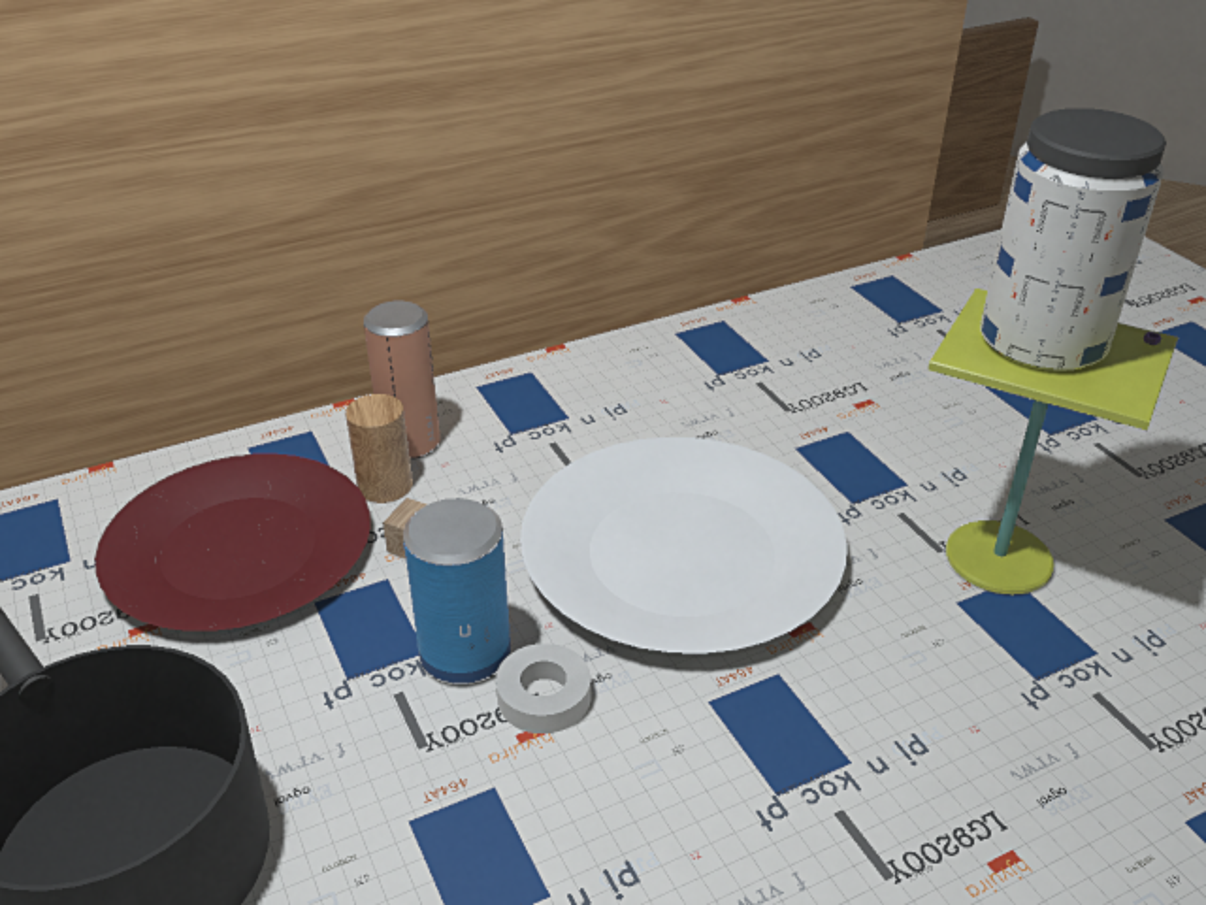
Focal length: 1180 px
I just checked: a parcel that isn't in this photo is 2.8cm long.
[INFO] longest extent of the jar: 16.7cm
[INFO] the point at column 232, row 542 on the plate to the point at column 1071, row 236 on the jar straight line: 65.8cm
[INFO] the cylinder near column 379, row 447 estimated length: 9.2cm
